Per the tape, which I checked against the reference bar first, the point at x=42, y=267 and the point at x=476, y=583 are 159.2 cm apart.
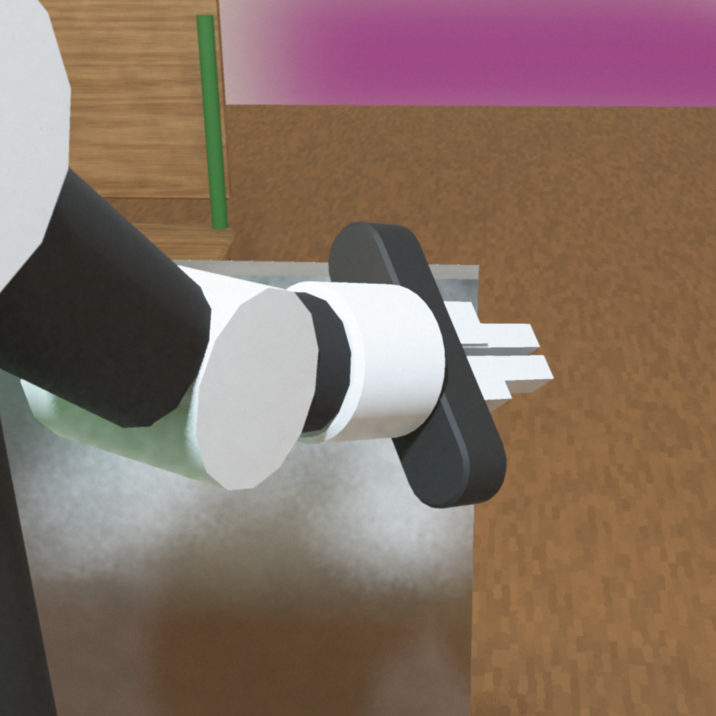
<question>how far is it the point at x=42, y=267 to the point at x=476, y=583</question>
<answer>159.2 cm</answer>
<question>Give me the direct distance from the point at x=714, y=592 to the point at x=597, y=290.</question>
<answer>107.6 cm</answer>
